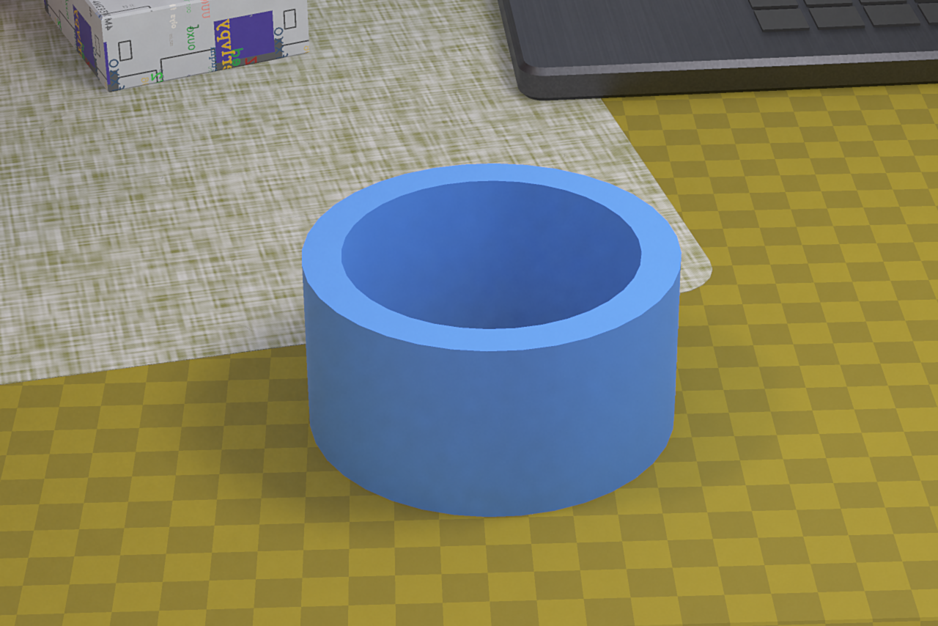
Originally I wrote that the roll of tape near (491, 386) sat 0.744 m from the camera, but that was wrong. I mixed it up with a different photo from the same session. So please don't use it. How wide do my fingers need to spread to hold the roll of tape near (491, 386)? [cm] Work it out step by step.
Distance from the camera ~ 59.7 cm
Edges: (305, 340), (677, 340)
Size in pixels = 677 - 305 = 372 px
Focal length ~ 2380 px
True size = distance from the camera * size in pixels / focal length = 59.7 * 372 / 2380 = 9.3 cm
